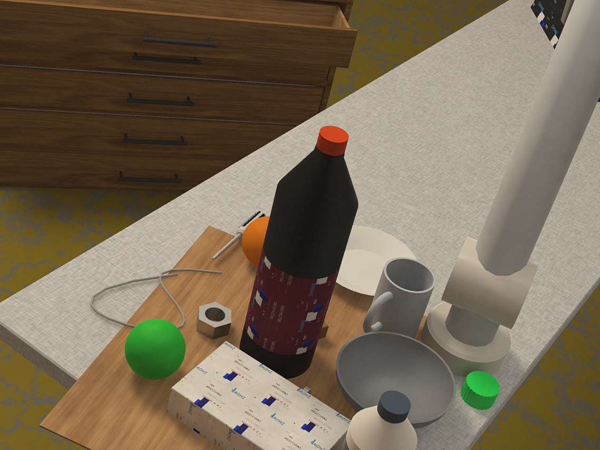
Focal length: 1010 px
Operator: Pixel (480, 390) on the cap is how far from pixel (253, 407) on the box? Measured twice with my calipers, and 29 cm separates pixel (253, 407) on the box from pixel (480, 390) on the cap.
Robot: 29 cm
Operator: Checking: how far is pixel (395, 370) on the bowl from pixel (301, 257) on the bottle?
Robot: 23.5 cm
